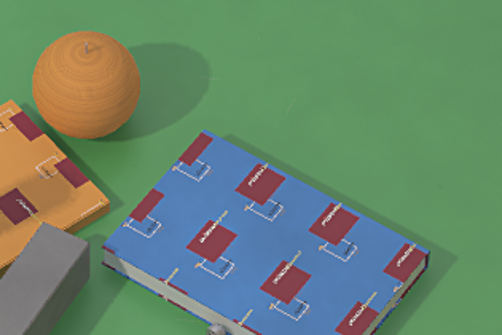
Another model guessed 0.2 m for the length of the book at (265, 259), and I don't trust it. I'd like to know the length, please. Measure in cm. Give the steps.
Distance from the camera ≈ 275.3 cm
Endpoints: (149, 192), (381, 322)
Size in the image = sqrt((381 - 149)^2 + (322 - 192)^2) = 266 px
Focal length ≈ 3870 px
Actual size = distance from the camera * size in the image / focal length = 275.3 * 266 / 3870 = 18.9 cm
